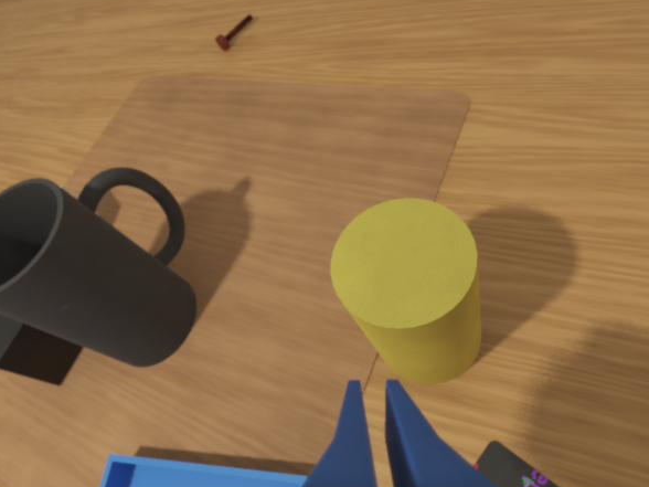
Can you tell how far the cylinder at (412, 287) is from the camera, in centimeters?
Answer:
16.1
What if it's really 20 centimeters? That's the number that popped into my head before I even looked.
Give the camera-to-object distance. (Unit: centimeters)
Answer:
16.1
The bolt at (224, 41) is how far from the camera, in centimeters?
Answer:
42
